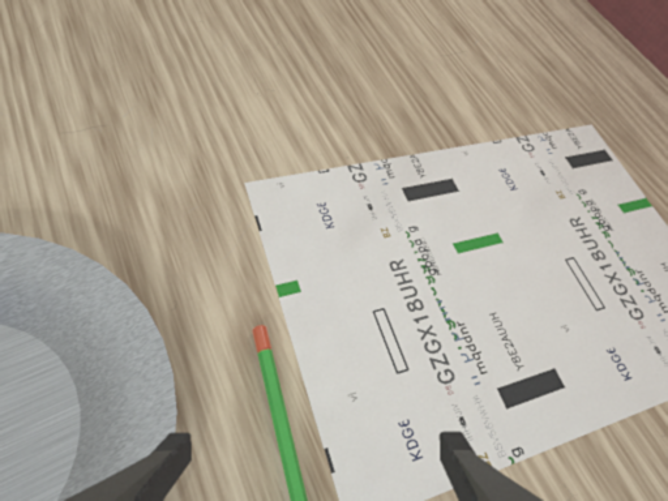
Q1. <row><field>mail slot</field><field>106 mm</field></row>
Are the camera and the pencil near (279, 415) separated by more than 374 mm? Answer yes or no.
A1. No.

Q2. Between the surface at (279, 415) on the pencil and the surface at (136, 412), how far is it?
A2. That's roughly 68 mm.

